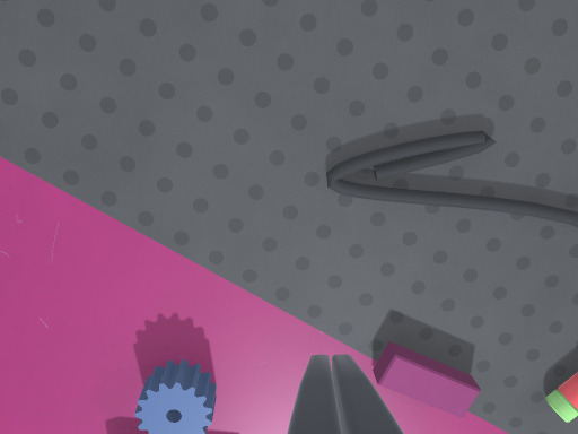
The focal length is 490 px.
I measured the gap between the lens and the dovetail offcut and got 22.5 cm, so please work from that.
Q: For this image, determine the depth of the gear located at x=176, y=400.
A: Close to 24 cm.
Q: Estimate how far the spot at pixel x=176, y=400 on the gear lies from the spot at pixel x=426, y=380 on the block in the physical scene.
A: 12.4 cm or so.
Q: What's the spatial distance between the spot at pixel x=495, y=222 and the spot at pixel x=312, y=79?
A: Somewhere around 11.3 cm.
